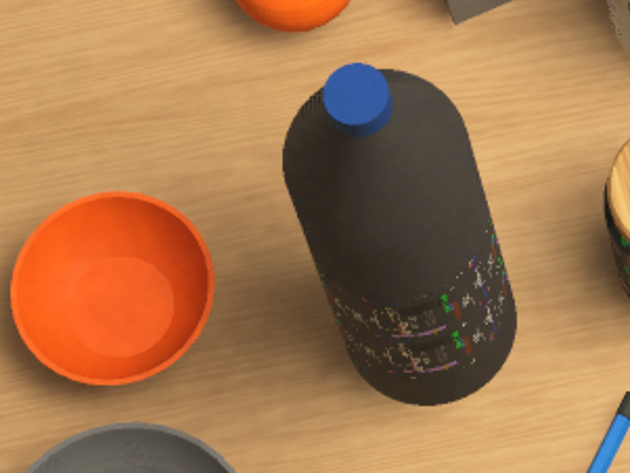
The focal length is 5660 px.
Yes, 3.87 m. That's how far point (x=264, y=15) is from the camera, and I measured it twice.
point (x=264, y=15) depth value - 3.87 m.
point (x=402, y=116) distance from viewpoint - 3.48 m.
